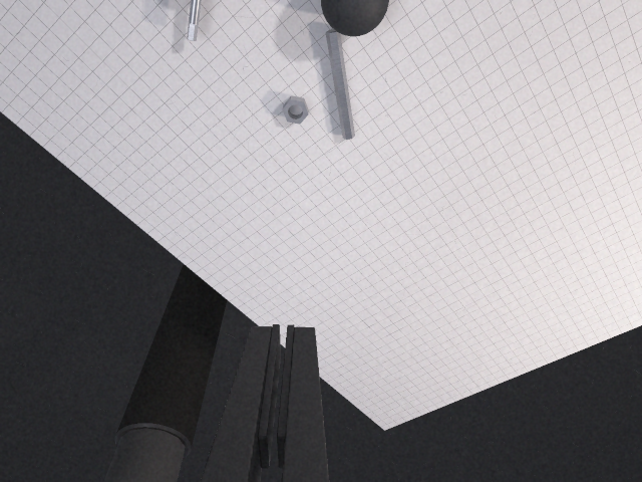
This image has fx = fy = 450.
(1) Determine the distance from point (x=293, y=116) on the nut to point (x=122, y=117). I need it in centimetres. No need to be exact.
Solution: 12 centimetres
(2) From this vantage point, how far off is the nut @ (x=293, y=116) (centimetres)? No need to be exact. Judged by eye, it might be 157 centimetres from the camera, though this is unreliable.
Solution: 32 centimetres
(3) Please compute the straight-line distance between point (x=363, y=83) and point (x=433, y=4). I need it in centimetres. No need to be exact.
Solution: 6 centimetres
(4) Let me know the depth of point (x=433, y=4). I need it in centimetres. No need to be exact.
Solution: 28 centimetres
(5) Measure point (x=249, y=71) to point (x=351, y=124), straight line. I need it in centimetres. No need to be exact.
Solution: 8 centimetres
